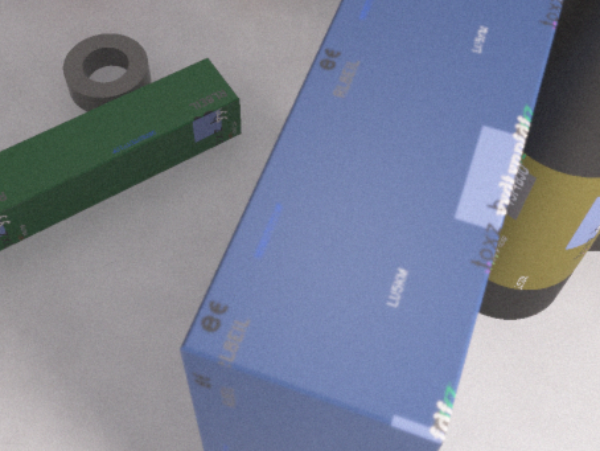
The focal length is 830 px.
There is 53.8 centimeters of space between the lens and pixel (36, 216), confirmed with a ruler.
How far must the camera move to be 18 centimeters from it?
That comes to 35.8 centimeters.
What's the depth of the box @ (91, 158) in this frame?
The depth is 53.8 centimeters.
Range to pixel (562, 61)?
35.9 centimeters.
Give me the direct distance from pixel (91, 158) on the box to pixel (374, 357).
Straight line: 39.9 centimeters.
